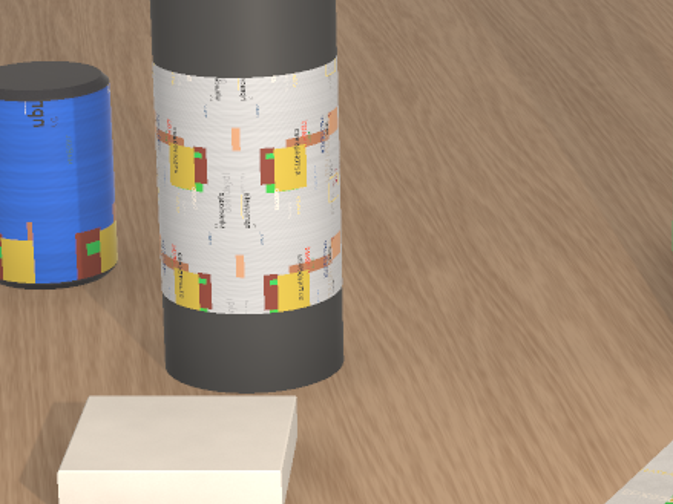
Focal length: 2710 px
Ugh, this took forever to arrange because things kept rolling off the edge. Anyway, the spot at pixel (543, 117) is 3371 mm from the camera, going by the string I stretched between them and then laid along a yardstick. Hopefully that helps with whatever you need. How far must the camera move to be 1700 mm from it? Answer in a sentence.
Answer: That comes to 1671 mm.
